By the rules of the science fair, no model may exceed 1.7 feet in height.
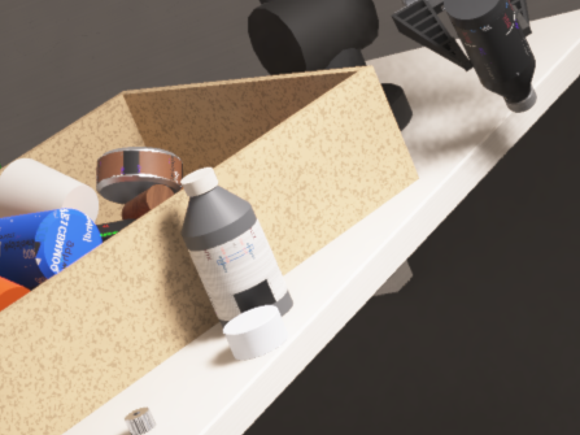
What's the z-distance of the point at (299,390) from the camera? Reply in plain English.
Looks like 15.3 feet.
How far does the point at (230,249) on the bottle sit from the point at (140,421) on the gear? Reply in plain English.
The distance is about 0.6 feet.
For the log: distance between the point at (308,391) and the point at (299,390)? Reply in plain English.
I'd say 0.1 feet.
